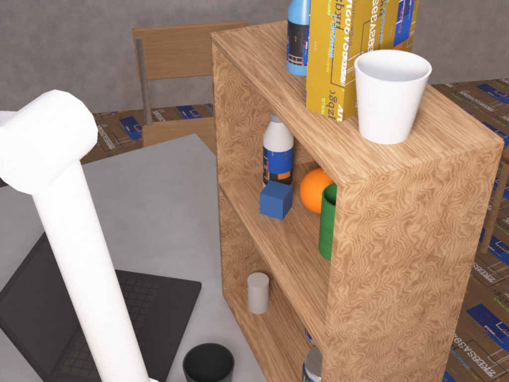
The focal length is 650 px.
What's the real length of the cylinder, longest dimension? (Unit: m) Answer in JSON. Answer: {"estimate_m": 0.087}
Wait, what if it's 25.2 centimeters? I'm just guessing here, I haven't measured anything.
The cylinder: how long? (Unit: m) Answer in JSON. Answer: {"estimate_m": 0.087}
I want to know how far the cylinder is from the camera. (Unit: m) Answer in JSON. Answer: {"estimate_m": 1.303}
